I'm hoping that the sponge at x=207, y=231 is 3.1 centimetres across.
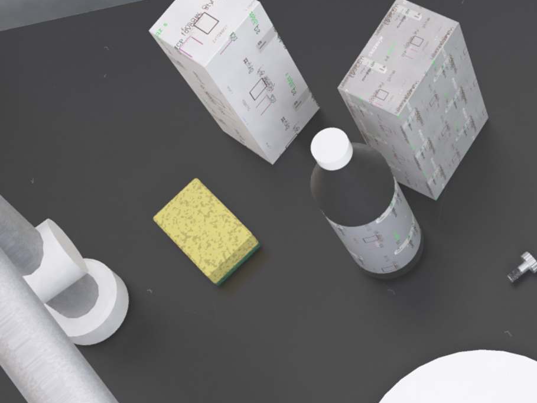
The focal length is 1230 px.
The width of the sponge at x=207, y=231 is 5.7 centimetres.
